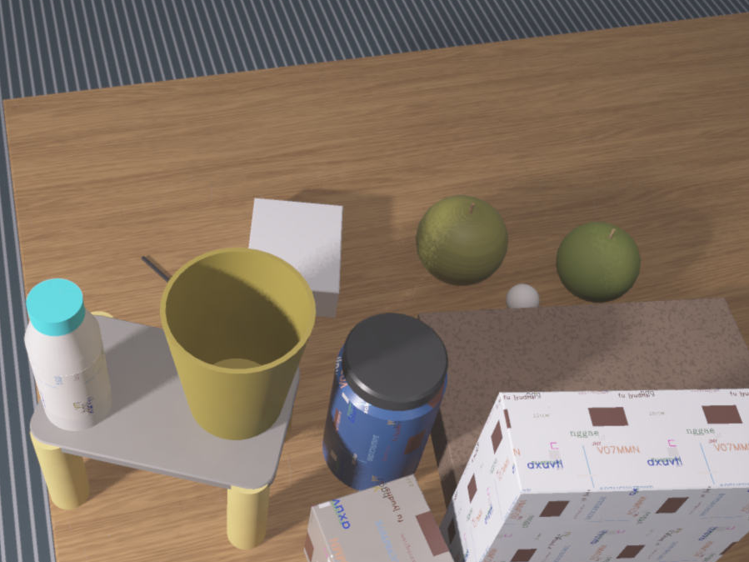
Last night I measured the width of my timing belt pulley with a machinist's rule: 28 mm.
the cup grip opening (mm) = 82
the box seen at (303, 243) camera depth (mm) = 769
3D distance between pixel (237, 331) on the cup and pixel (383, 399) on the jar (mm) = 106
